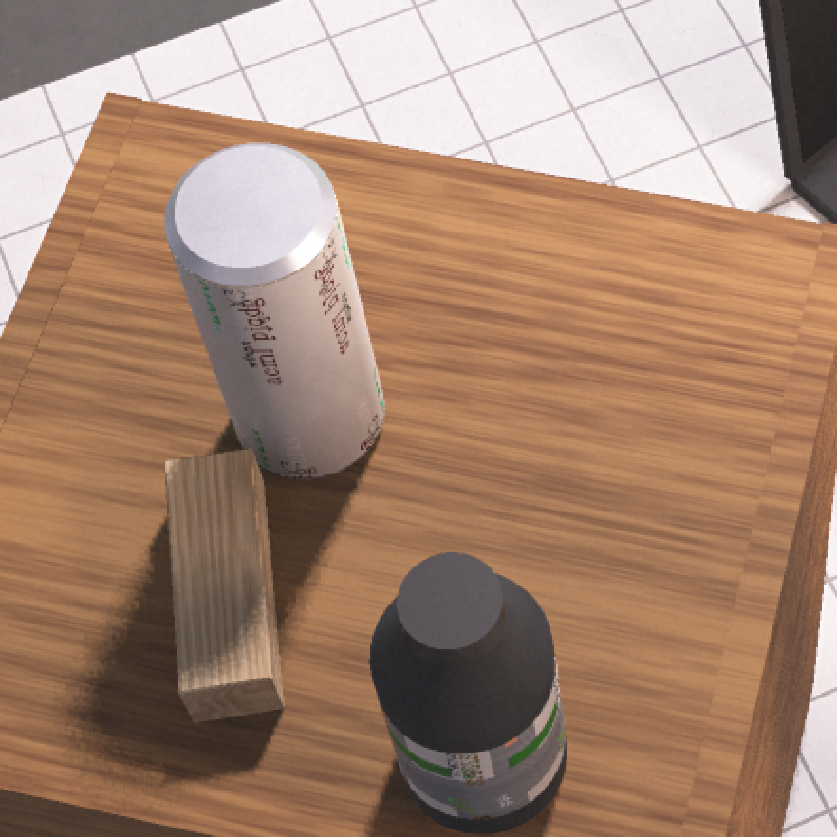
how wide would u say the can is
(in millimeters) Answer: 51
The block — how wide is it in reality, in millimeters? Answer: 32
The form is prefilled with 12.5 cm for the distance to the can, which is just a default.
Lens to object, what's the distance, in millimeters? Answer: 714
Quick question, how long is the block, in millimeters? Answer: 90
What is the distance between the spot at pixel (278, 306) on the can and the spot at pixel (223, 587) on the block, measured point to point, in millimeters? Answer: 108
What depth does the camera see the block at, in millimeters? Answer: 765
